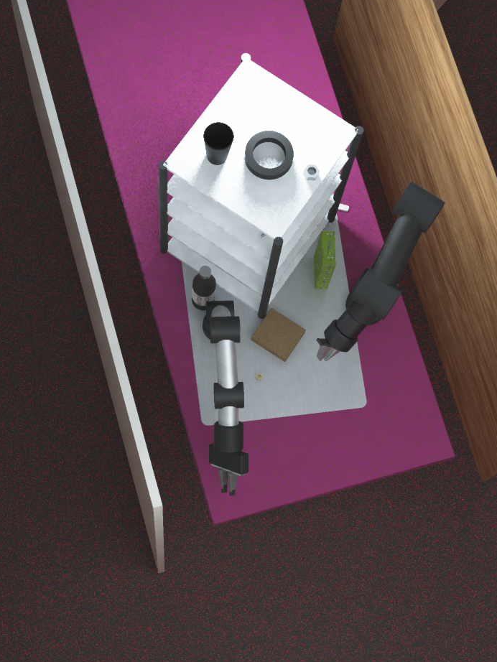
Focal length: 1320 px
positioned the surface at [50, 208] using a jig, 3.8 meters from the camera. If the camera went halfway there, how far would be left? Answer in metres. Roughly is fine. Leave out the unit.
1.9
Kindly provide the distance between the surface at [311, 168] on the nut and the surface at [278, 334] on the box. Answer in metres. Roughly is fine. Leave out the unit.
0.5
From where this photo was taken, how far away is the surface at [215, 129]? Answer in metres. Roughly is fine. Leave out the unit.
2.6
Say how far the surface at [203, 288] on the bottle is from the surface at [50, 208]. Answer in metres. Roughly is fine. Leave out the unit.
1
